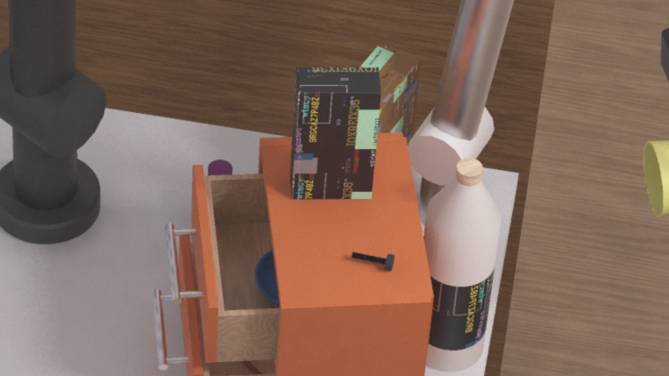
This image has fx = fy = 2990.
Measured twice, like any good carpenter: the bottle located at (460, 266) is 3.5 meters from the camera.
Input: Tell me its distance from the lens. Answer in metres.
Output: 3.5
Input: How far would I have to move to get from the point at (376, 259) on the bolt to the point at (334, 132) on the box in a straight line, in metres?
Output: 0.15
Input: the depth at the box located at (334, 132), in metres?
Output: 3.41
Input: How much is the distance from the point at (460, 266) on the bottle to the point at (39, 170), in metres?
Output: 0.56
